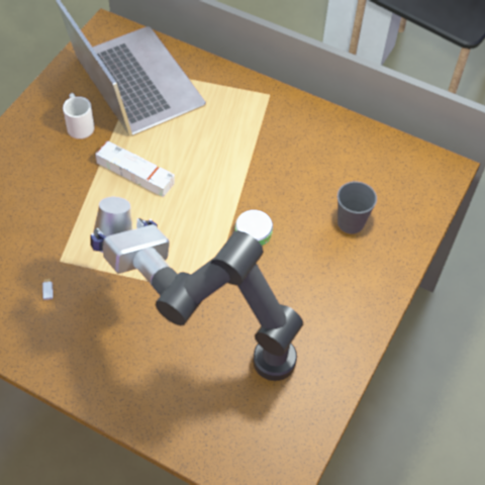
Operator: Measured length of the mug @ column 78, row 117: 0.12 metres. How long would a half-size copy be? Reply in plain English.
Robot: That would be 0.06 metres.
